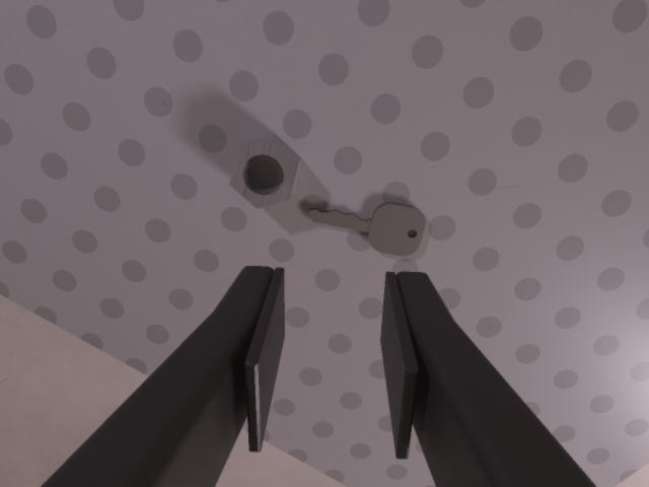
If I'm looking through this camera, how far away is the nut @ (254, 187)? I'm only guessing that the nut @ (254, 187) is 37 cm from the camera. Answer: 19.4 cm
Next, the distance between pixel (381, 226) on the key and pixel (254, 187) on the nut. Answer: 5.8 cm
